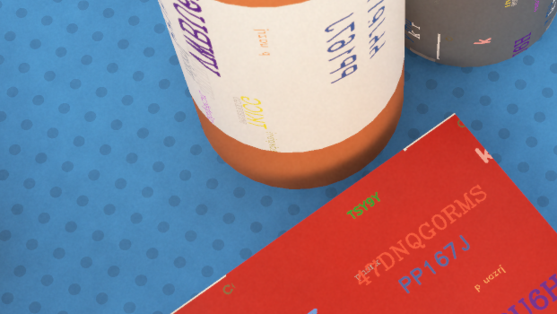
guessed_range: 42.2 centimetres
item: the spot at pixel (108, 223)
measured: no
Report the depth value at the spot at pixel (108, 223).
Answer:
55 centimetres
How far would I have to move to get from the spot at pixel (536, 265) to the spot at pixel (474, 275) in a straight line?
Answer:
2.5 centimetres
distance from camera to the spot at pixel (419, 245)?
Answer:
50.9 centimetres
